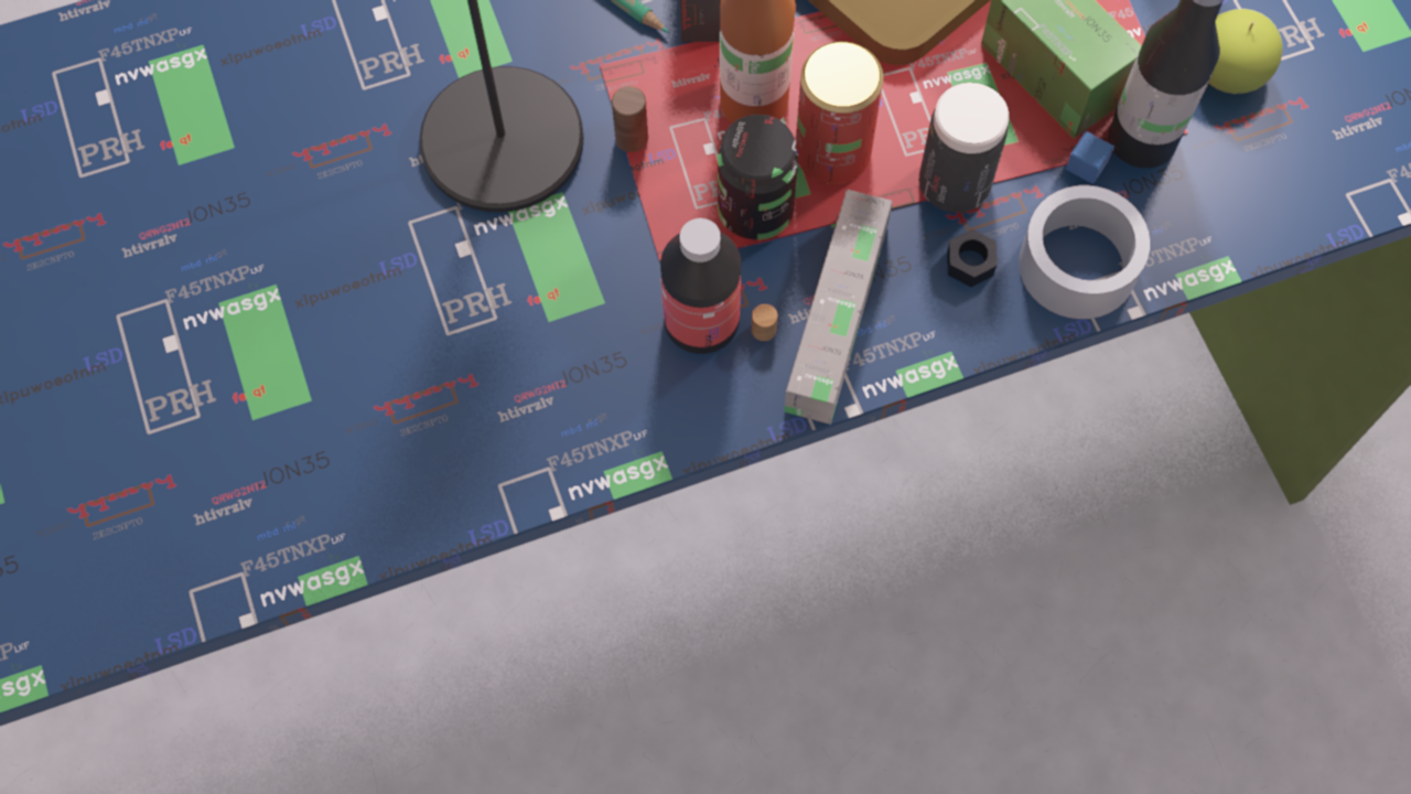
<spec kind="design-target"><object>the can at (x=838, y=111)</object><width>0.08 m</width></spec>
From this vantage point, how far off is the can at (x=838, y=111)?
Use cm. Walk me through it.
Actual size ≈ 6.3 cm
Edges: (798, 109), (876, 116)
Apparent size = √((876 − 798)² + (116 − 109)²) = 78 px
Focal length ≈ 1770 px
Depth = focal length × actual size / apparent size = 1770 × 6.3 / 78 = 143.0 cm
